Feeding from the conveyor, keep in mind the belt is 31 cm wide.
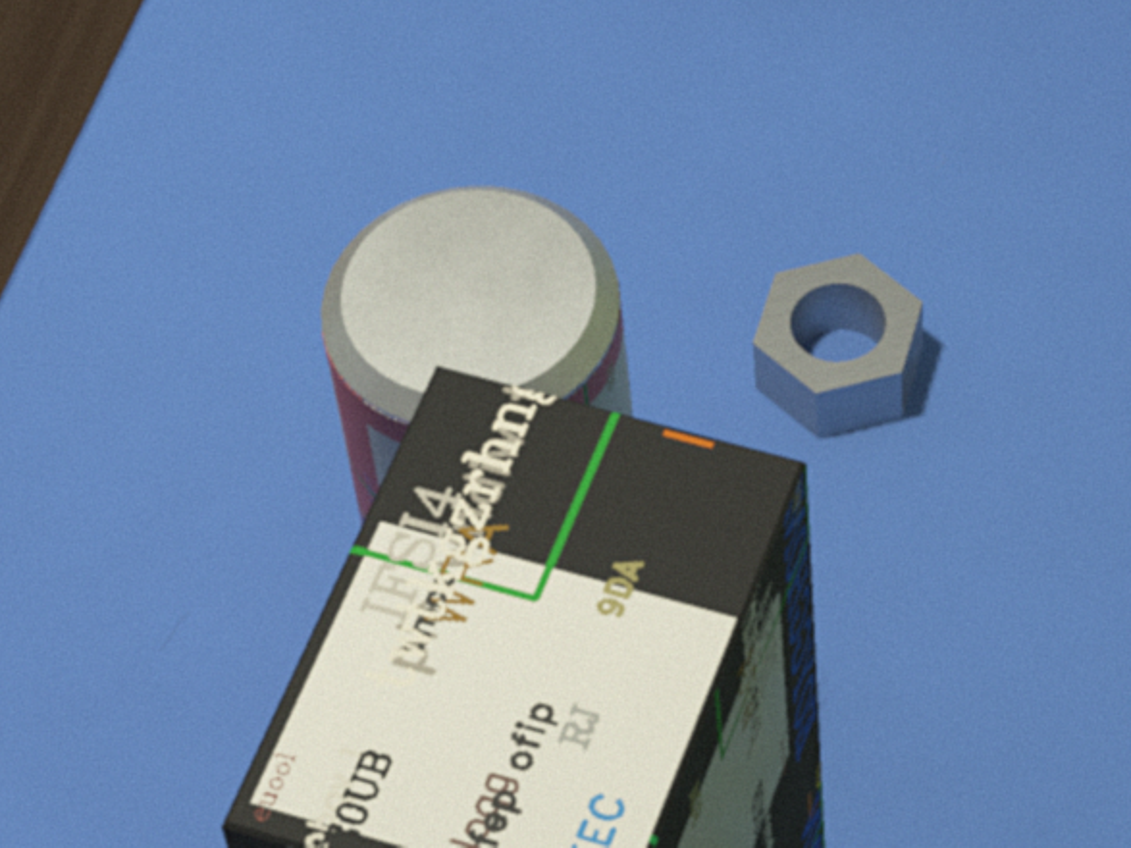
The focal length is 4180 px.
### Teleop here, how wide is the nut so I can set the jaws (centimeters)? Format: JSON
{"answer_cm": 3.5}

